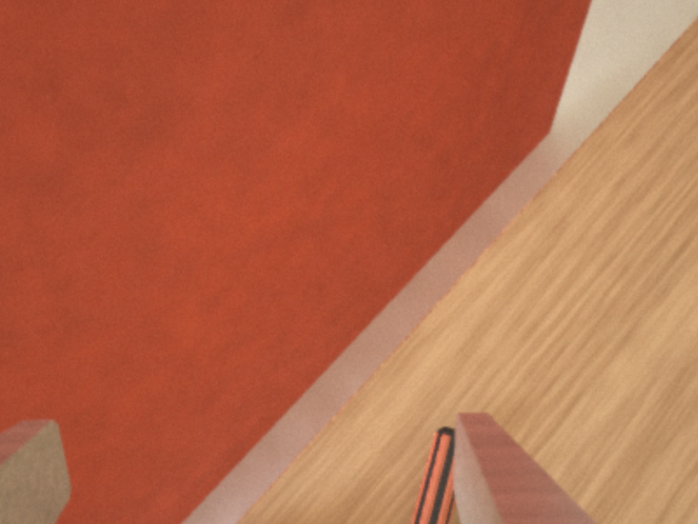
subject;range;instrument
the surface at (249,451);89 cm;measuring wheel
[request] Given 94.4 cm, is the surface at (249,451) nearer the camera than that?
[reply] Yes.
